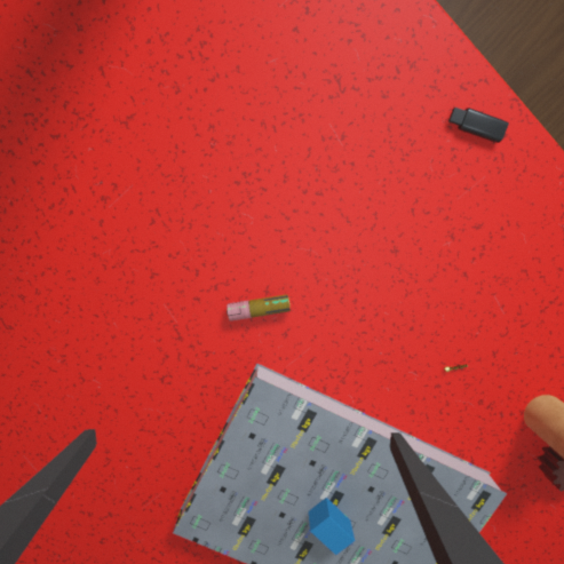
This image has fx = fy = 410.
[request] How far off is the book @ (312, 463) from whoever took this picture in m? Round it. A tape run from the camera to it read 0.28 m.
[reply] 0.28 m.
